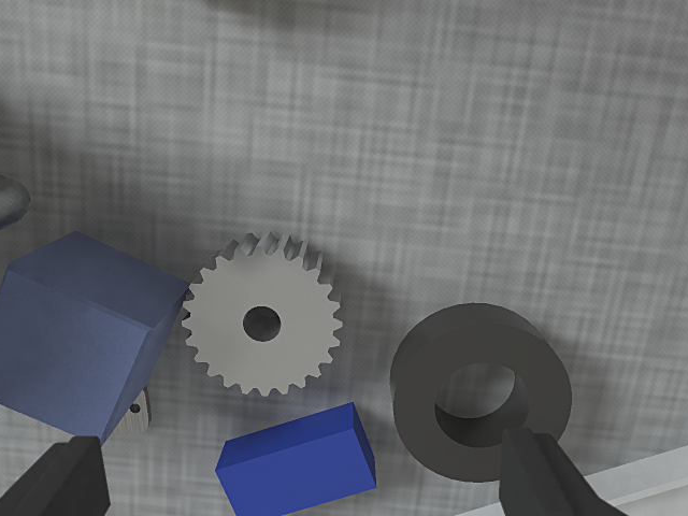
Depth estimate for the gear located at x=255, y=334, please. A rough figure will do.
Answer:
19 cm.
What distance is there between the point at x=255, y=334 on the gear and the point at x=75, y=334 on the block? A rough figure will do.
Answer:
5 cm.
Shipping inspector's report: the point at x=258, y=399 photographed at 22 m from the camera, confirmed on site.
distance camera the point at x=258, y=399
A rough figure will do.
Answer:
That 22 m doesn't fit this picture. I'd estimate 22 cm.
